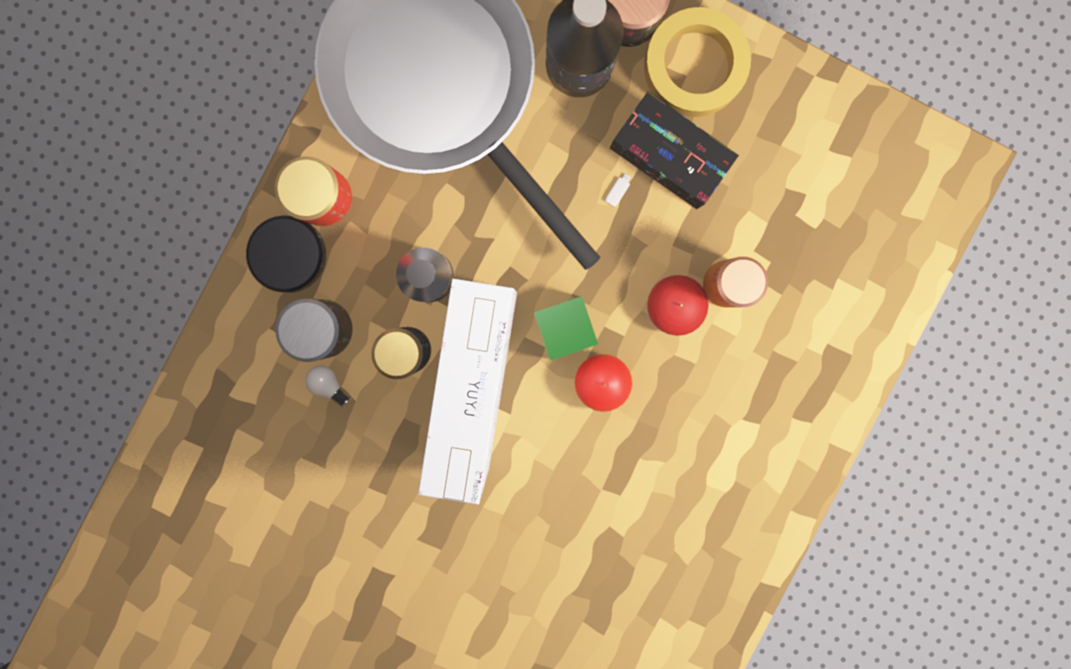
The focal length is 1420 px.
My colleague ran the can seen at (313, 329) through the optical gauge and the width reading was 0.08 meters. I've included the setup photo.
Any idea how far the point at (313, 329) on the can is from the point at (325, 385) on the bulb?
0.14 meters
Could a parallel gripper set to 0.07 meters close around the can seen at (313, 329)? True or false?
false
